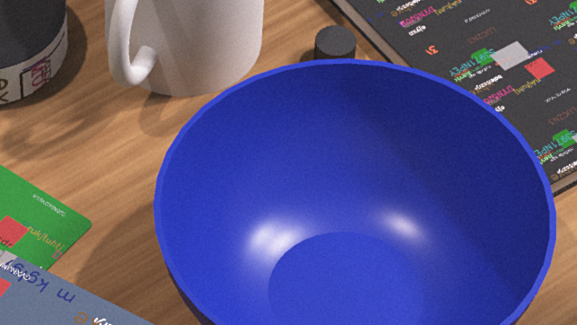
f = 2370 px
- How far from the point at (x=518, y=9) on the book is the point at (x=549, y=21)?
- About 1.7 centimeters
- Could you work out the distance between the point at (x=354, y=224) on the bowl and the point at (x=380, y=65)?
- About 7.8 centimeters
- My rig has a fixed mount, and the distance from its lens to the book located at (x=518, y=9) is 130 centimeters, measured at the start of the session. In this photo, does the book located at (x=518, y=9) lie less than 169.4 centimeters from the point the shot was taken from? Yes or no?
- Yes
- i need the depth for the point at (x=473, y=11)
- About 129.8 centimeters
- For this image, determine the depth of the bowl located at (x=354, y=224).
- About 120.9 centimeters
